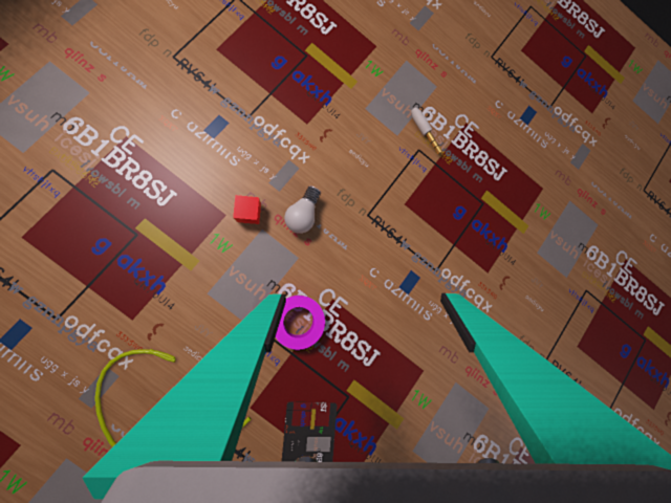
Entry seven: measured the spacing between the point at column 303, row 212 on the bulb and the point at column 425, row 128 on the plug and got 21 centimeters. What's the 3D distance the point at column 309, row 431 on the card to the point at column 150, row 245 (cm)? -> About 28.9 cm
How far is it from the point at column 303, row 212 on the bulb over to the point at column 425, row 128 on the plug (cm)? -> 21 cm
